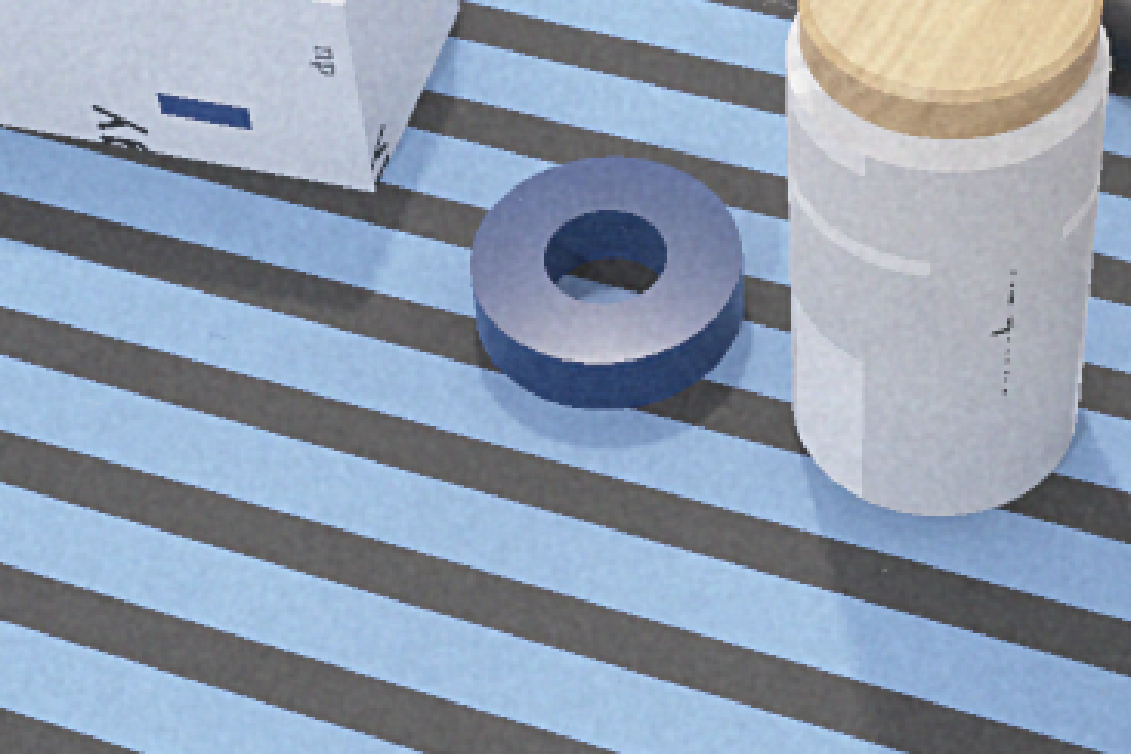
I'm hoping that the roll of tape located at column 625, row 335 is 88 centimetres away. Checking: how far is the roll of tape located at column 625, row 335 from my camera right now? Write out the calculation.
Physical size ≈ 6.9 cm
Edge pixels: (474, 284), (743, 284)
Apparent size = 743 - 474 = 269 px
Focal length ≈ 2930 px
Depth = focal length × physical size / apparent size = 2930 × 6.9 / 269 = 75.2 cm
